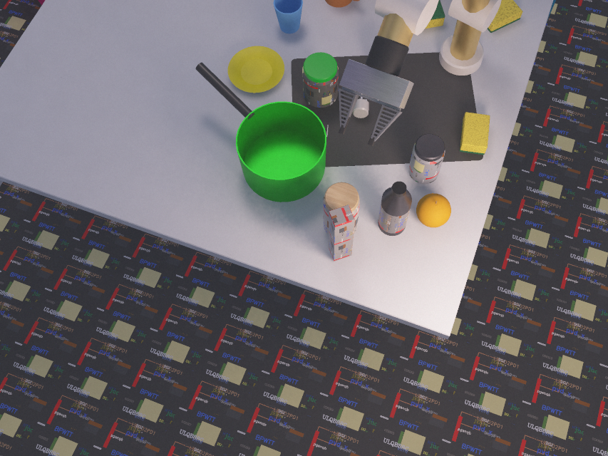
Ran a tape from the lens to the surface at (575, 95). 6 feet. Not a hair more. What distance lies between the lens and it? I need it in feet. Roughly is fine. 6
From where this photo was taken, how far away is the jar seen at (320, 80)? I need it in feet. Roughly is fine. 4
